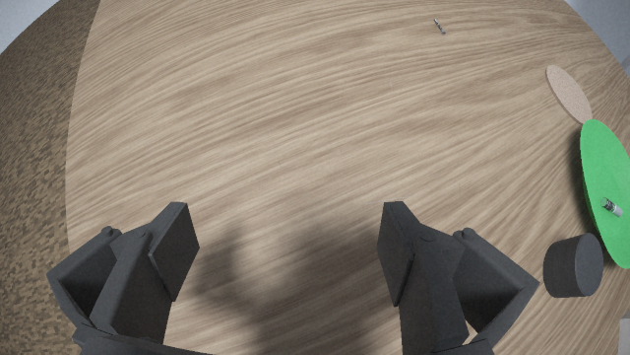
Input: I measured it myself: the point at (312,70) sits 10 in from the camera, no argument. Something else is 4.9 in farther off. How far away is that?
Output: 14.9 in.
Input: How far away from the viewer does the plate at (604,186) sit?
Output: 8.1 in.
